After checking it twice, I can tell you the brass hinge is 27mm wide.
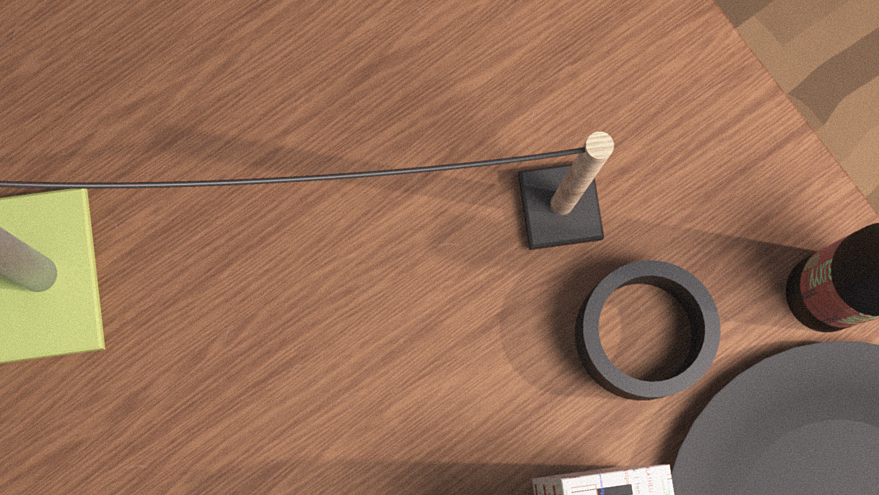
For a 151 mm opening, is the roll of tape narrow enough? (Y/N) Y
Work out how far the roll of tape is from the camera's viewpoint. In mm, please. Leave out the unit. 1089
